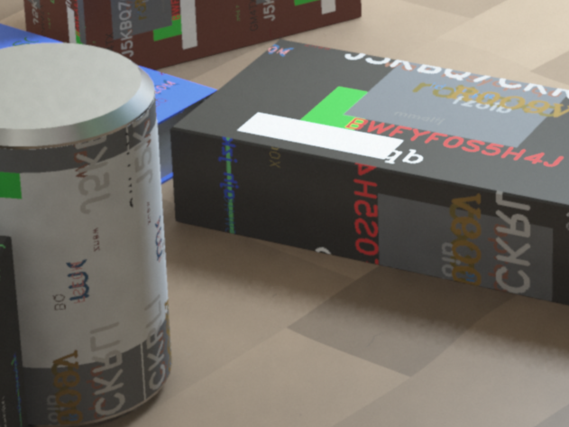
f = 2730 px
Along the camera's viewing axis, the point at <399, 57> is 1152 mm out.
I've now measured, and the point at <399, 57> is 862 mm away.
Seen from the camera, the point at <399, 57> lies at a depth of 862 mm.
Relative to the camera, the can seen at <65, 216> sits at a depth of 641 mm.
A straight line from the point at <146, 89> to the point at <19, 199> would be 42 mm long.
